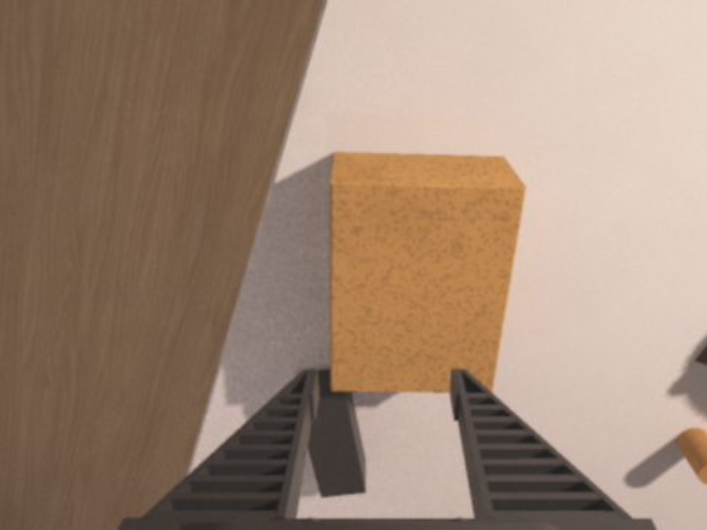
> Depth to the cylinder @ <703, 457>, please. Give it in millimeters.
380 mm.
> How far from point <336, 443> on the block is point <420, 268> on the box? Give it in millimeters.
153 mm.
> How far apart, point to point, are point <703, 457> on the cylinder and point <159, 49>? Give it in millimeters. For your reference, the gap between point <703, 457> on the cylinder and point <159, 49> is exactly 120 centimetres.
1200 mm.
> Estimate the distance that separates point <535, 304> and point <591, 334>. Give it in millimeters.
51 mm.
